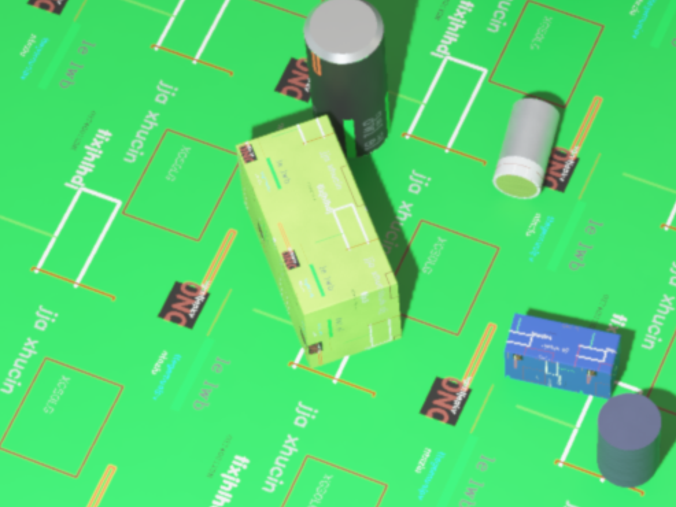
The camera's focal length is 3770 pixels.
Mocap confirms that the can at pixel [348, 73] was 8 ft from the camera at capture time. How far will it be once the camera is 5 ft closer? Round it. It works out to 3 ft.
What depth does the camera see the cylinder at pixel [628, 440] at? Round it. 8 ft.
